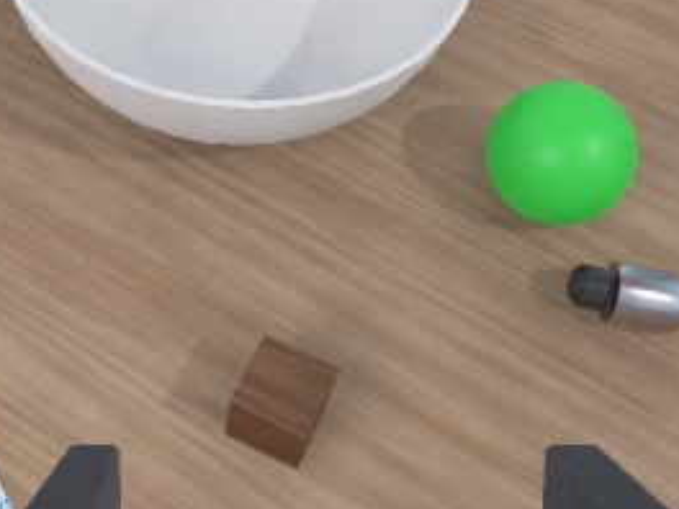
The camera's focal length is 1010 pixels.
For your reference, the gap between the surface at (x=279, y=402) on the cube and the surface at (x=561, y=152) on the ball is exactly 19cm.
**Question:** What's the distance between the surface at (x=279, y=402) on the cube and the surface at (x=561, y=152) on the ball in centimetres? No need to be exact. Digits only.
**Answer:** 19

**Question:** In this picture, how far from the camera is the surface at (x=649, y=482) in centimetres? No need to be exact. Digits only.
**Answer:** 51

